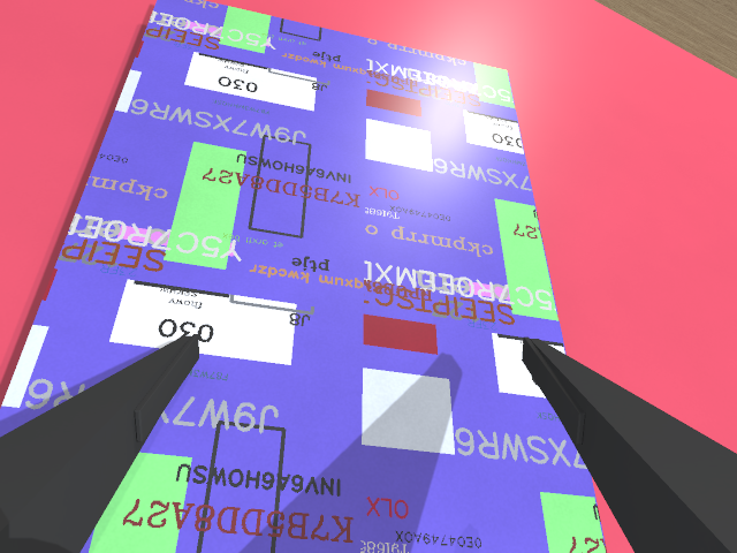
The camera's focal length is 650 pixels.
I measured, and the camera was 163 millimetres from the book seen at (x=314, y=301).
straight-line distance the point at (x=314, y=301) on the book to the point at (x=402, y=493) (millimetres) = 51
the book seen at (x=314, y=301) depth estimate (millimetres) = 163
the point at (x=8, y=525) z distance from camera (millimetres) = 68
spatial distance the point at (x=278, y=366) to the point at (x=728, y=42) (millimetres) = 2261
